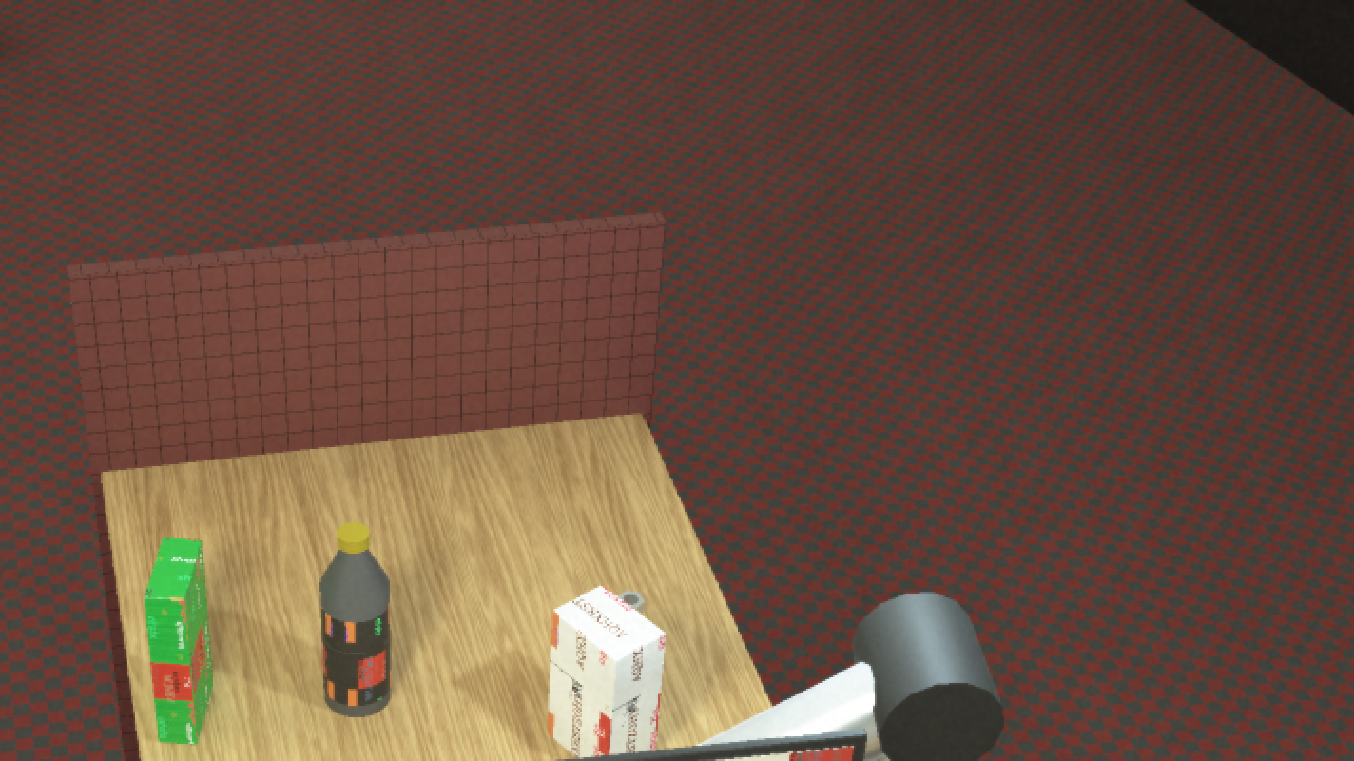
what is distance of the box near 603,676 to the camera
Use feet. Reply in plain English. The distance from the camera to the box near 603,676 is 6.9 ft.
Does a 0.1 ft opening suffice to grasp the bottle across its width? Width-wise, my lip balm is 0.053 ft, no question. no
